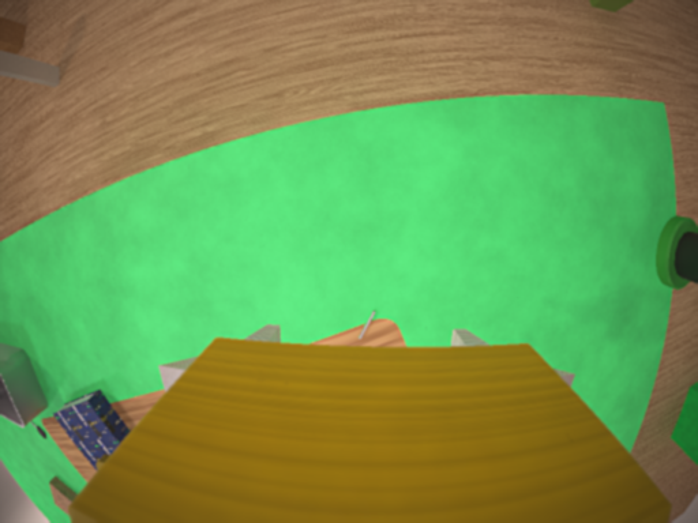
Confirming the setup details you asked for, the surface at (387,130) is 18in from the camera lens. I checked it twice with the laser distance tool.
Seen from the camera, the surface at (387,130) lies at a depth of 18in.
